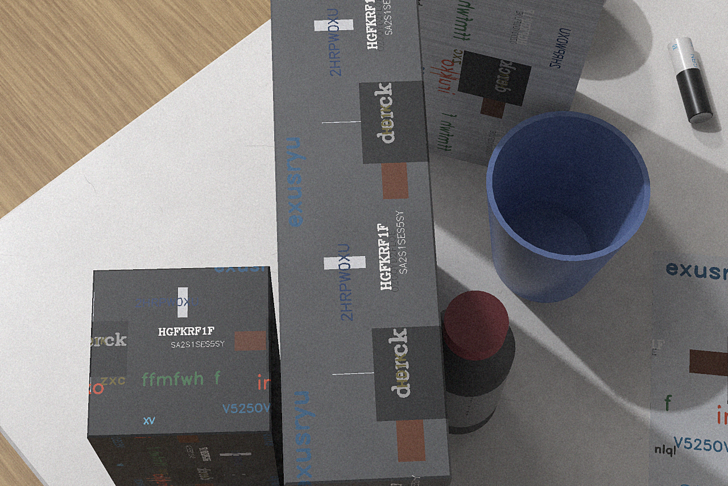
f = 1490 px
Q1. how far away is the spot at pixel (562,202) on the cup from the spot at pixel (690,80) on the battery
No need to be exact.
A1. Just about 0.11 m.

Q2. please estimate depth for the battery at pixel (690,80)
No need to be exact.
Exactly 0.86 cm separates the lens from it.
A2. About 0.86 m, going by the photo. Is 0.86 cm a typo?

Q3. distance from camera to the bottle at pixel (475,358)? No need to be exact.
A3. Approximately 0.69 m.

